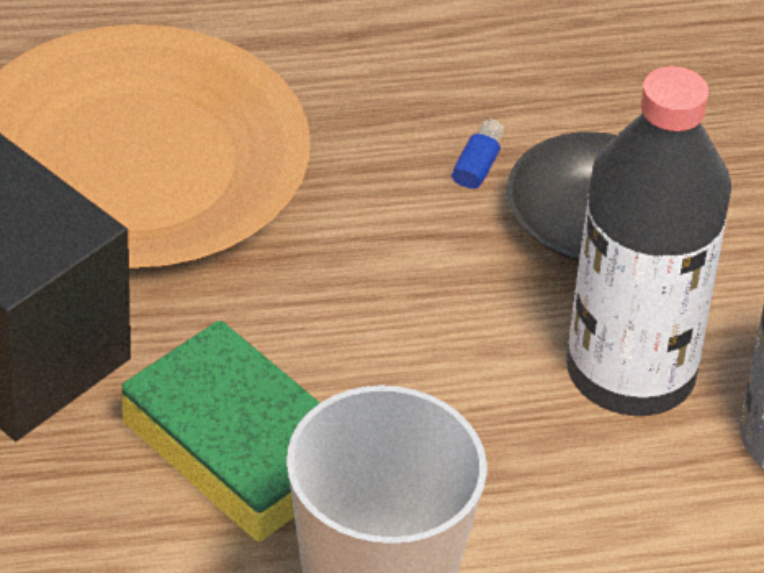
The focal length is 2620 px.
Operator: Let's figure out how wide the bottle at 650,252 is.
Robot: 0.06 m
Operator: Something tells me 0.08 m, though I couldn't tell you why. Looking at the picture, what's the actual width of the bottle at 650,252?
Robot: 0.06 m
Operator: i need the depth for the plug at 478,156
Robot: 1.44 m
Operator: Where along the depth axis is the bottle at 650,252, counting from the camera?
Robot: 1.24 m
